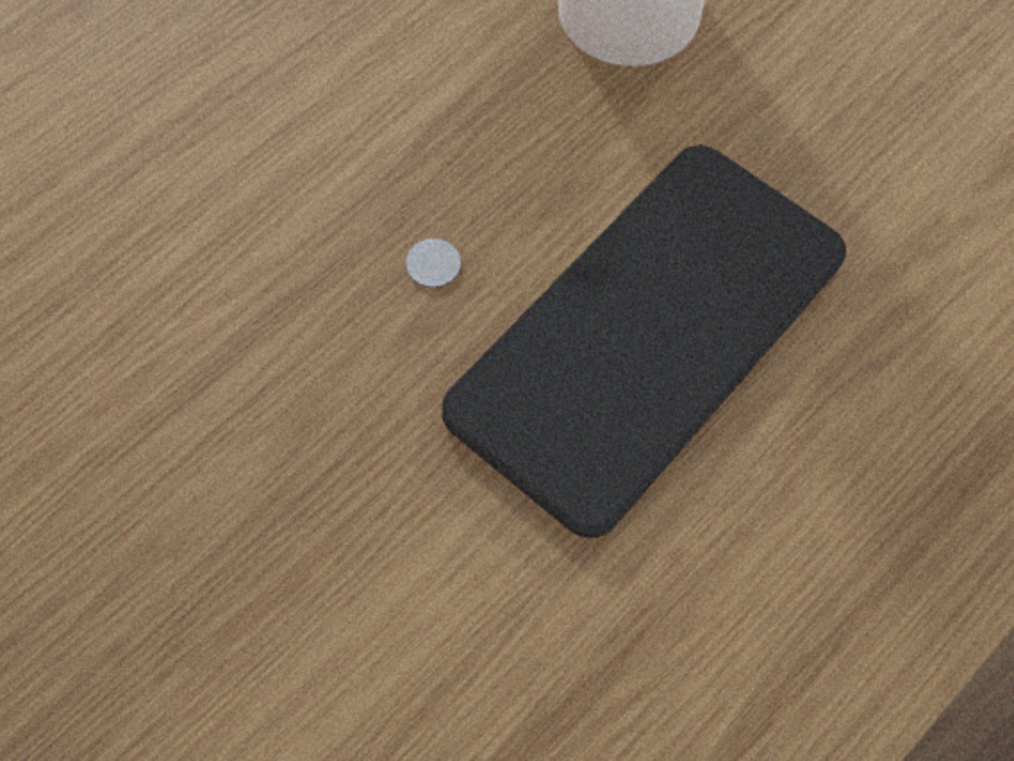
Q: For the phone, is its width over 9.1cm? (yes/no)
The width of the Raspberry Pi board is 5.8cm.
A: No
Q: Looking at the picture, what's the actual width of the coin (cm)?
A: 2cm wide.
